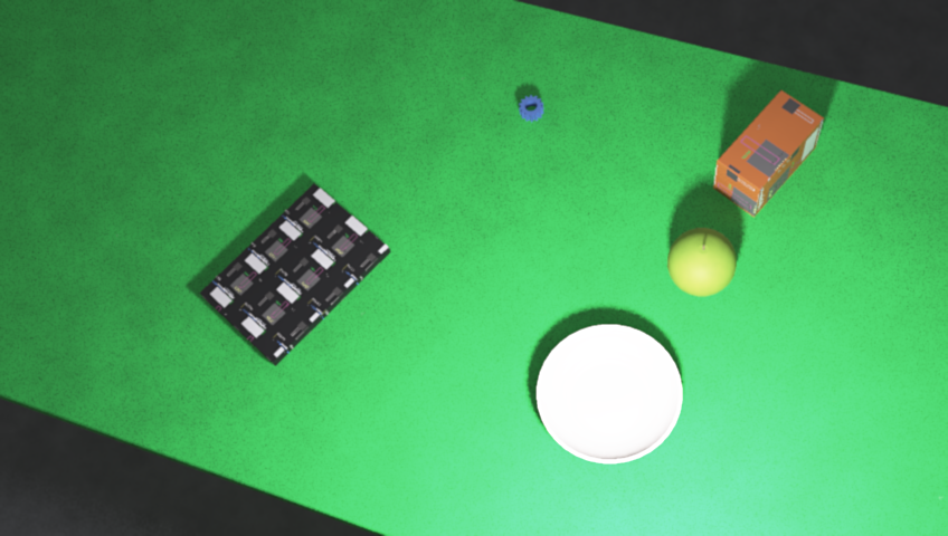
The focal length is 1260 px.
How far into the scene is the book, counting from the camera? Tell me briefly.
Roughly 1.58 m.
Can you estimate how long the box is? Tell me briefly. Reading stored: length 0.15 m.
0.15 m, going by the figure you gave.
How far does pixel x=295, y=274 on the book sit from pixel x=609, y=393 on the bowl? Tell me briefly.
It comes to 0.43 m.
